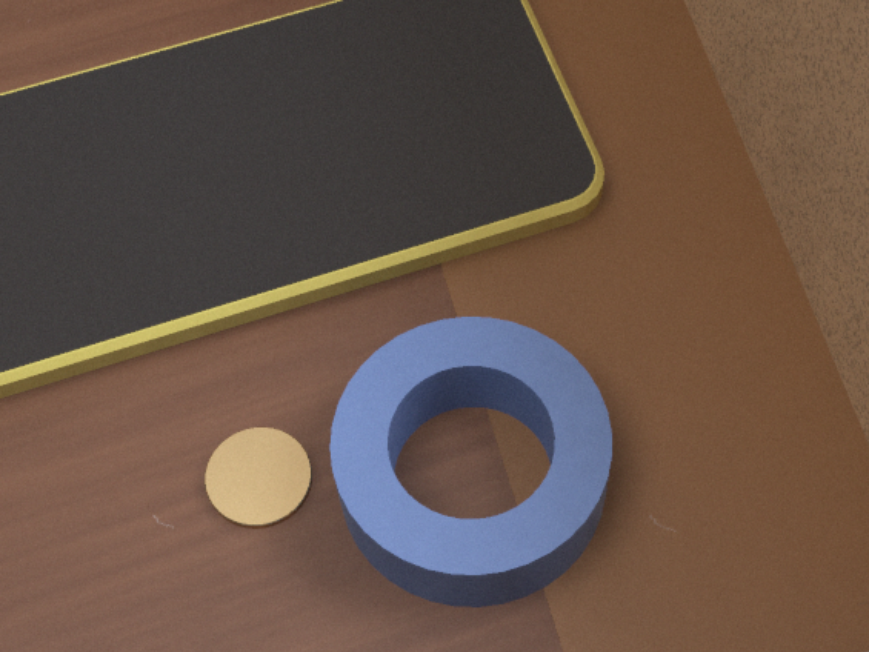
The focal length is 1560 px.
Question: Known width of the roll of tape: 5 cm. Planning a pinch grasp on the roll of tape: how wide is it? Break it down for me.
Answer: Actual span ≈ 5.0 cm, as given
No estimate is needed, so the answer is 5.0 cm.
